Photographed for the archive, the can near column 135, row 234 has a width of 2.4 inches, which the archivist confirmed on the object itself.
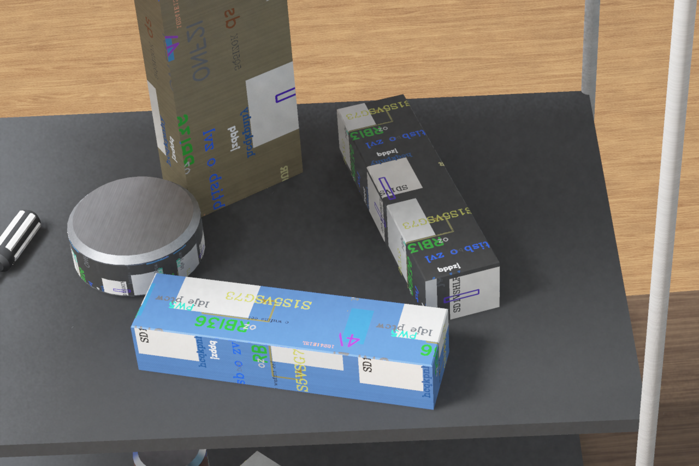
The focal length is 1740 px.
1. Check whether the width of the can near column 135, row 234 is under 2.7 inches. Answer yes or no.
yes
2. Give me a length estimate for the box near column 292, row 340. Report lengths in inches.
approximately 5.4 inches
